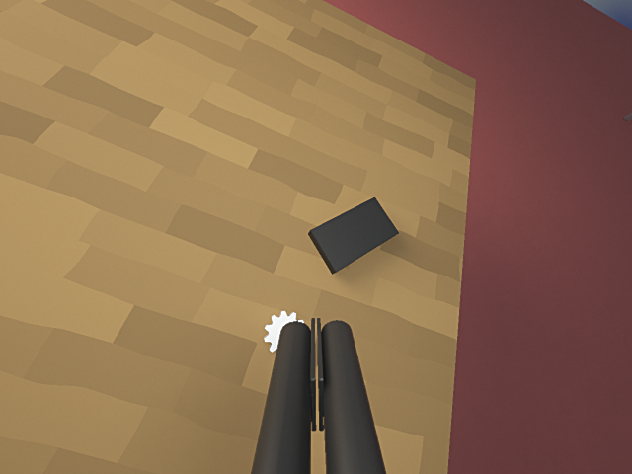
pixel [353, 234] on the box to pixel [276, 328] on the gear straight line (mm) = 173
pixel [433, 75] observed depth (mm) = 558
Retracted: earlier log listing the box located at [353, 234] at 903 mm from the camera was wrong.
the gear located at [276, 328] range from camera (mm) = 286
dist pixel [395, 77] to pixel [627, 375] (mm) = 1910
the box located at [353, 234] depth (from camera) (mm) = 351
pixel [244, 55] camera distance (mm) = 437
